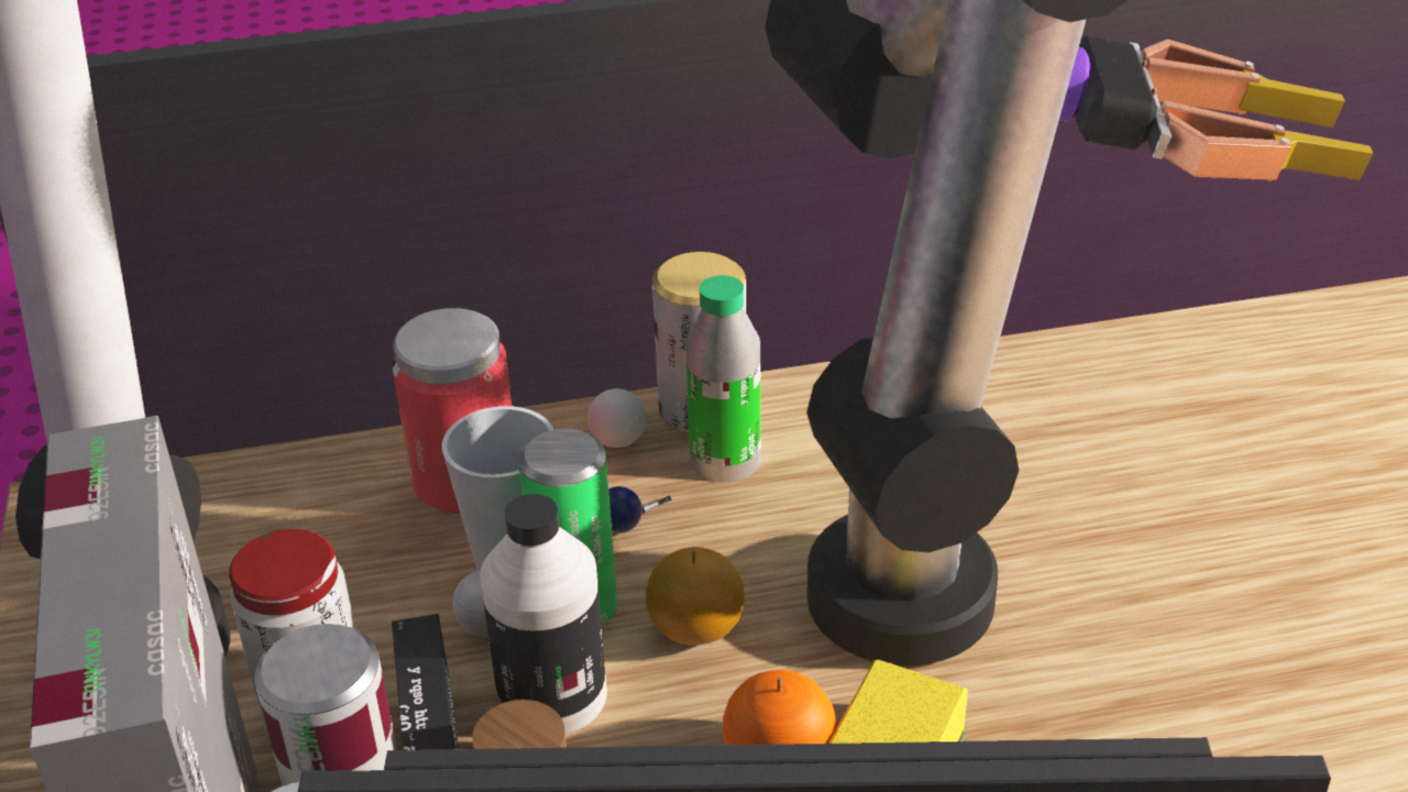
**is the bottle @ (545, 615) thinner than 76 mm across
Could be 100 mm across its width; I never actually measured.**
yes

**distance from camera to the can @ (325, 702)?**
approx. 901 mm

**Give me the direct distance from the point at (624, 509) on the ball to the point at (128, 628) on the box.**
approx. 464 mm

